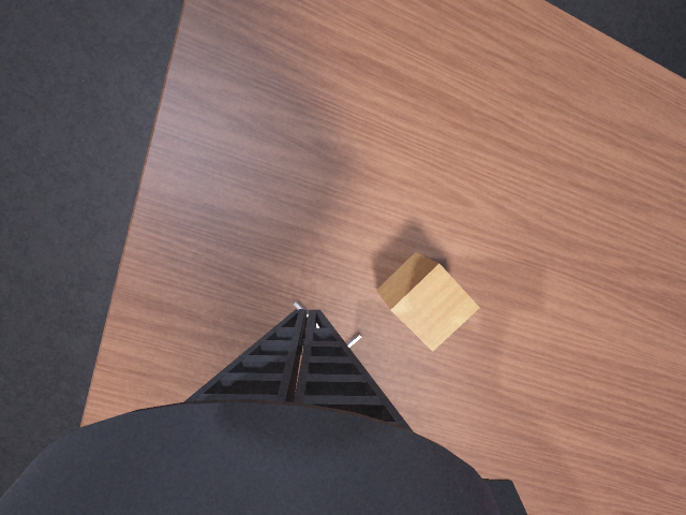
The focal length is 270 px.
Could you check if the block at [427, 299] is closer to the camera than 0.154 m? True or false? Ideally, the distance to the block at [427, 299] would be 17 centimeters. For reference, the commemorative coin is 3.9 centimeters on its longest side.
True

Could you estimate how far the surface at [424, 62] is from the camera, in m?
0.136 m

